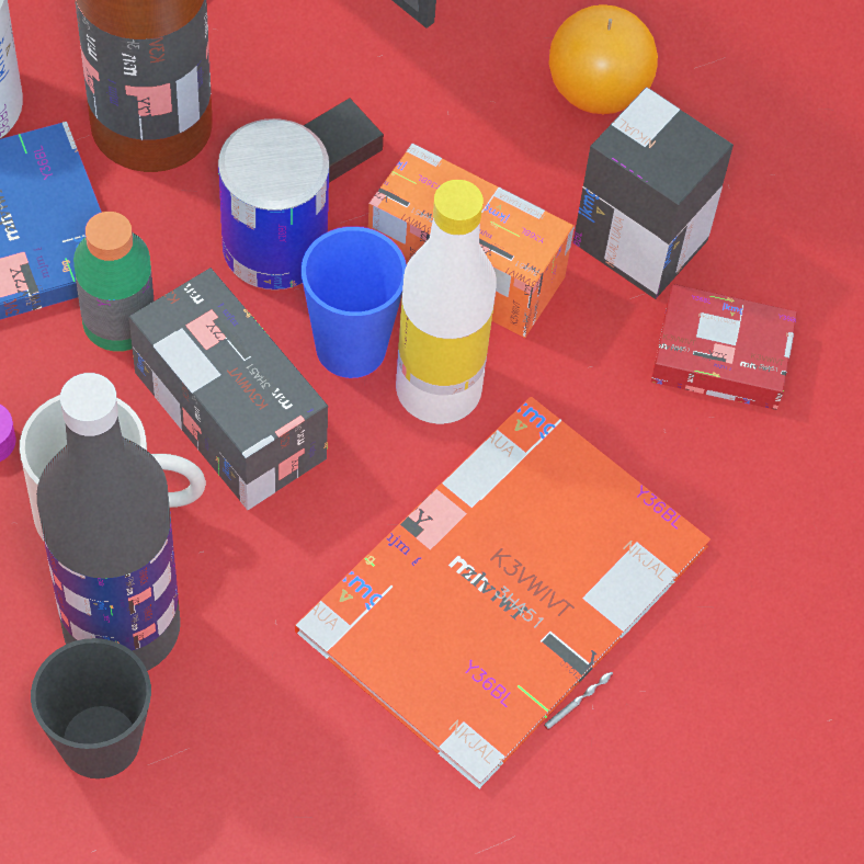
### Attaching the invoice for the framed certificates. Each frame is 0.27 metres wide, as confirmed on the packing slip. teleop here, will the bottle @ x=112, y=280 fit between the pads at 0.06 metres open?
yep

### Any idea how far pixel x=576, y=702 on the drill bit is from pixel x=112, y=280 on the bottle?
about 0.41 metres

